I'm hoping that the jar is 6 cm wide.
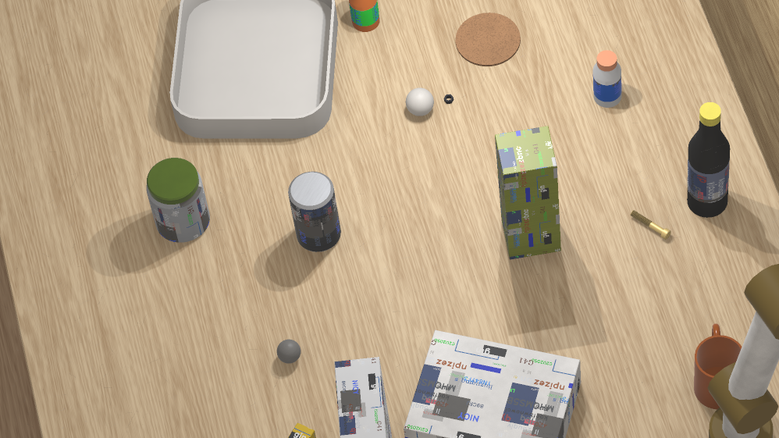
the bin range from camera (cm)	429
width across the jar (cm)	8
